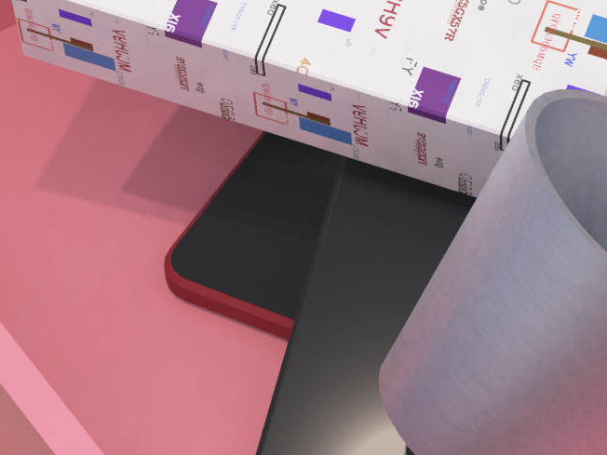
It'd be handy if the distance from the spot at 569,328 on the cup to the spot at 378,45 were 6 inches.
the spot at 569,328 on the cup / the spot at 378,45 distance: 5 inches
